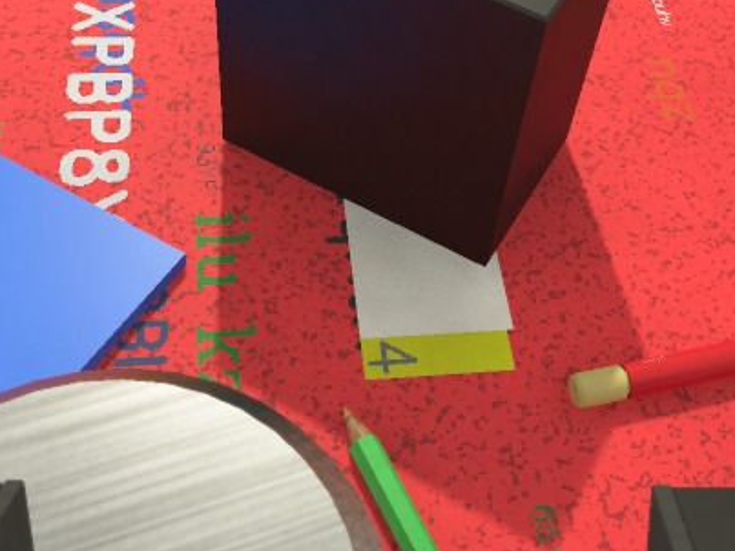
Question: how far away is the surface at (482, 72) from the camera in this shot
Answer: 0.247 meters.

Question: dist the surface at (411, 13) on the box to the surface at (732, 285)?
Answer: 0.125 meters.

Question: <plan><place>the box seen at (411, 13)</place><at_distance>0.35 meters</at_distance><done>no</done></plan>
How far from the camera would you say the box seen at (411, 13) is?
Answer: 0.245 meters.

